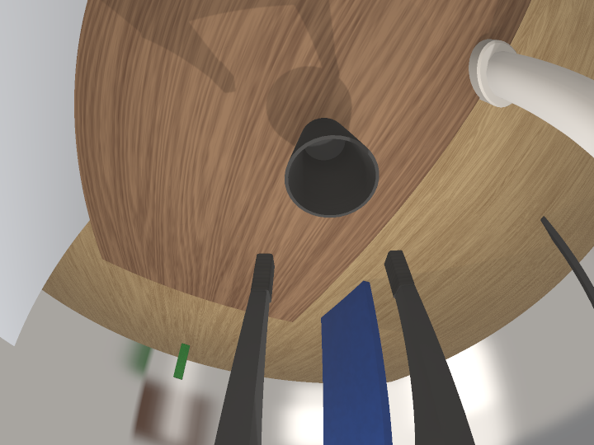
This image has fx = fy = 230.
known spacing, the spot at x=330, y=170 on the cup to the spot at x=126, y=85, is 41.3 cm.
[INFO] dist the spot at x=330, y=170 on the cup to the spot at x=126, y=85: 41.3 cm.
